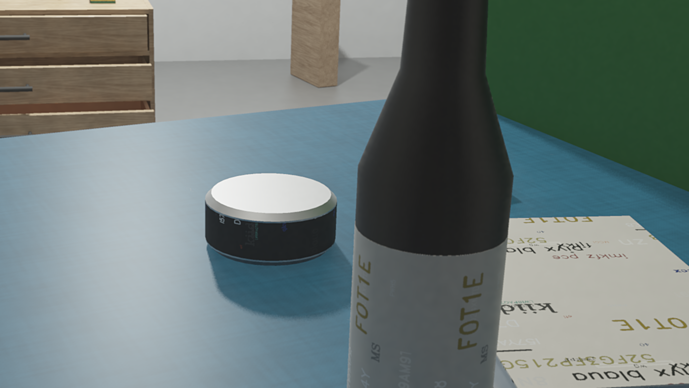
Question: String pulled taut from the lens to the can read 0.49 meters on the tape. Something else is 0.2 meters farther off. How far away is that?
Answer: 0.69 meters

